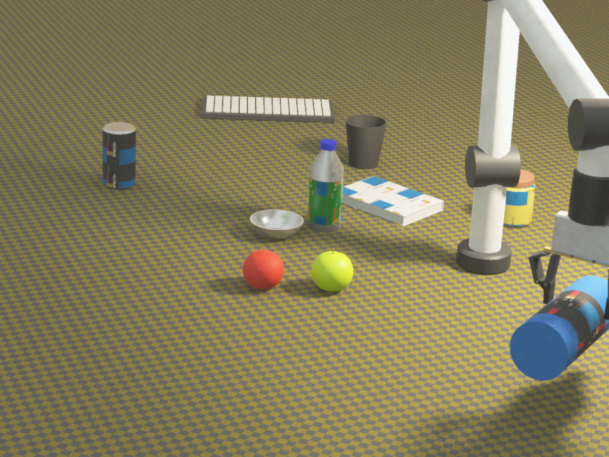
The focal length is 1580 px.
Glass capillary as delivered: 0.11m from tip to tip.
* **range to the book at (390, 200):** 3.1m
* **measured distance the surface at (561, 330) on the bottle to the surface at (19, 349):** 0.8m
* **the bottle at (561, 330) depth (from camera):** 2.2m
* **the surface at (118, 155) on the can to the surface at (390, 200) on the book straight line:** 0.5m
